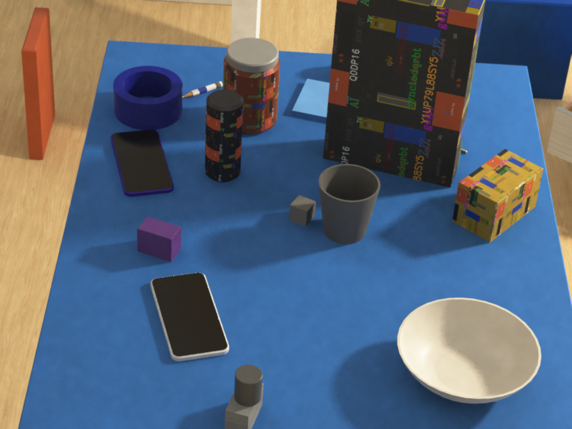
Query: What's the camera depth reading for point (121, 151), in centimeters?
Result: Estimated at 215 cm.
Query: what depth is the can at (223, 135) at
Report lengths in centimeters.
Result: I'd estimate 206 cm.
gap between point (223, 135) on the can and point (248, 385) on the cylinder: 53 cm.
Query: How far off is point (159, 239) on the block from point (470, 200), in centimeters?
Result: It comes to 49 cm.
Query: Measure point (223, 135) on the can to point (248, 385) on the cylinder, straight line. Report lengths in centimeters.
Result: I'll go with the given 53 cm.
